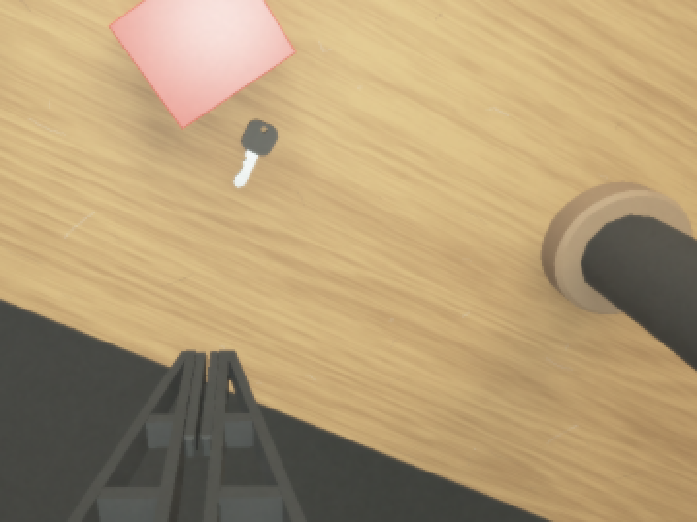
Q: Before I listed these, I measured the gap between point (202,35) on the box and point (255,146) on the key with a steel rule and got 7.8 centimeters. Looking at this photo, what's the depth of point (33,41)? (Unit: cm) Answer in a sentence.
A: The camera sees point (33,41) at a depth of 25.5 centimeters.
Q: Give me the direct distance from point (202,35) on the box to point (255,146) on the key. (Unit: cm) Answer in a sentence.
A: Measured in 3D, the distance from point (202,35) on the box to point (255,146) on the key is 7.8 centimeters.
